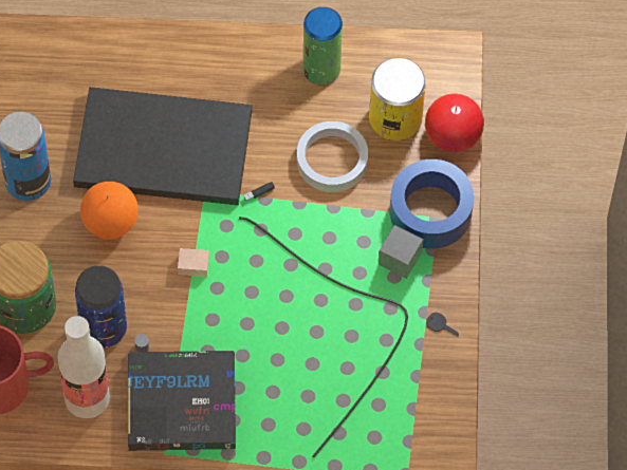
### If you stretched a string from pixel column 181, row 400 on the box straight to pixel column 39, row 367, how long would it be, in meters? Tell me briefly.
I'd say 0.2 m.

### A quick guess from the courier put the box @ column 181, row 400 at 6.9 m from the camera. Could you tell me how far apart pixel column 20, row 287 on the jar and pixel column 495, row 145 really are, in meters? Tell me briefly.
approx 1.16 m

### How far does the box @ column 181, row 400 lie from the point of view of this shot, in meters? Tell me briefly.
It's 3.95 m away.

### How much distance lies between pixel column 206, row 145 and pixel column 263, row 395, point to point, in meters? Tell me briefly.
Roughly 0.37 m in a straight line.

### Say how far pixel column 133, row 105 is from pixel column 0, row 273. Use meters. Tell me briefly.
Close to 0.36 m.

